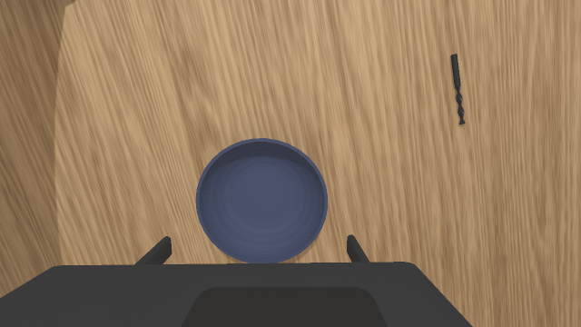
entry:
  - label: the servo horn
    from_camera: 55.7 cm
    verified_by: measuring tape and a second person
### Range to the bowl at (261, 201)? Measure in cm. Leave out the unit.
24.8

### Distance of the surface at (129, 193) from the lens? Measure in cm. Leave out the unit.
24.8

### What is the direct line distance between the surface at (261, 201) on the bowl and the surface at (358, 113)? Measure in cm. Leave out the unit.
12.7

